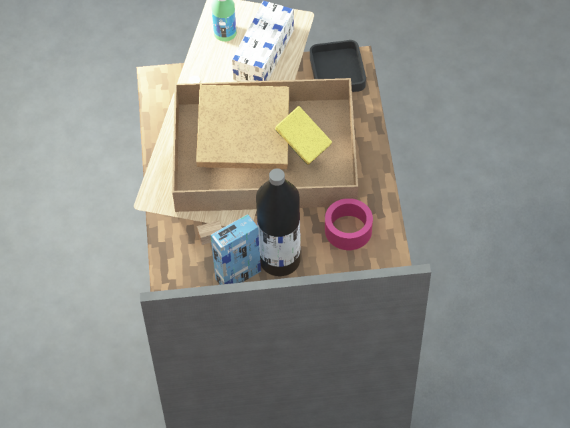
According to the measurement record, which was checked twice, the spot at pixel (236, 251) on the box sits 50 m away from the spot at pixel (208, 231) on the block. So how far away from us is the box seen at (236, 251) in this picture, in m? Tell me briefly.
Around 2.84 m.
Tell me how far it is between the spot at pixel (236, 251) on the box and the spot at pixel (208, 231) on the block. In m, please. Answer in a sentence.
I think there's been a mix-up: it looks like 0.17 m, not 50 m.
